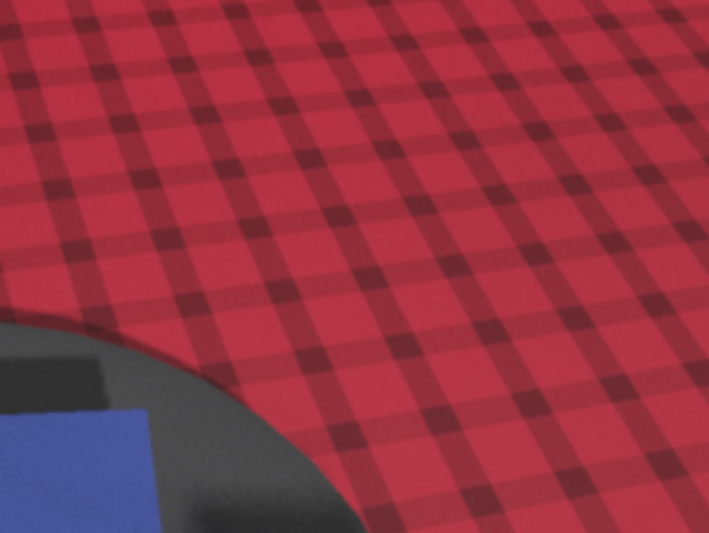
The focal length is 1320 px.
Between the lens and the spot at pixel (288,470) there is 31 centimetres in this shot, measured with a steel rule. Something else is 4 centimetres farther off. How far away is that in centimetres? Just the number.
35

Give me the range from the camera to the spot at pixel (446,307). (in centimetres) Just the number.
38.3

